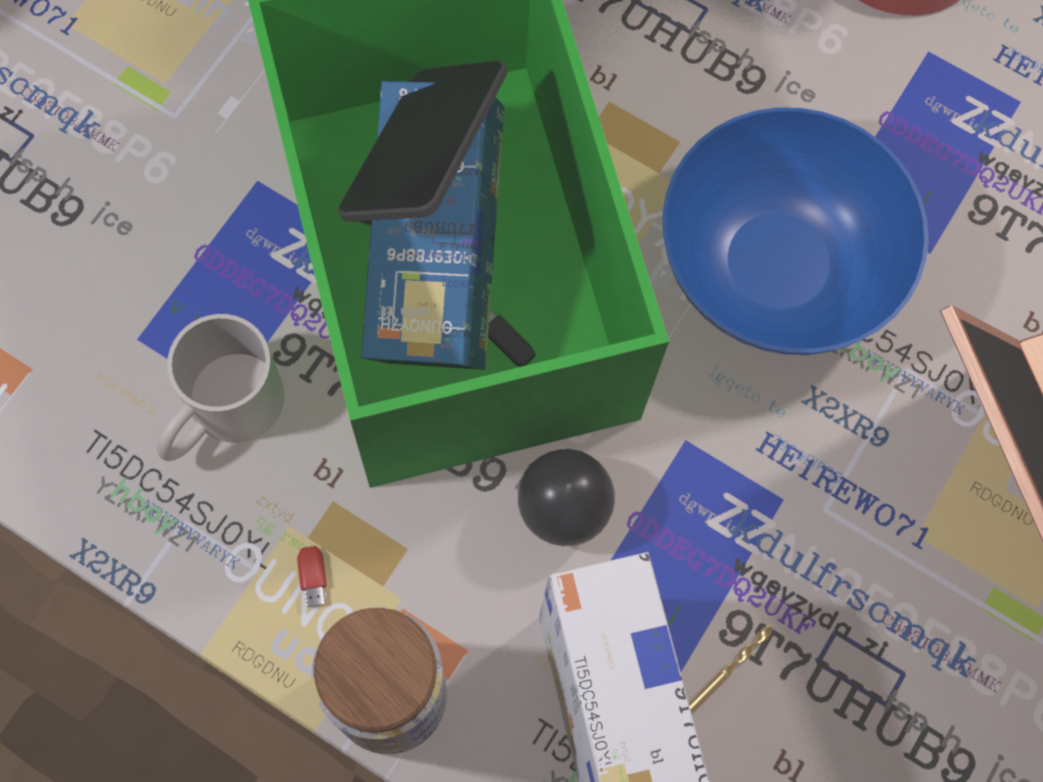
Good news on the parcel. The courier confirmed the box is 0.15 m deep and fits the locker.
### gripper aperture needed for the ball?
0.065 m.

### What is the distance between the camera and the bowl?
1.127 m.

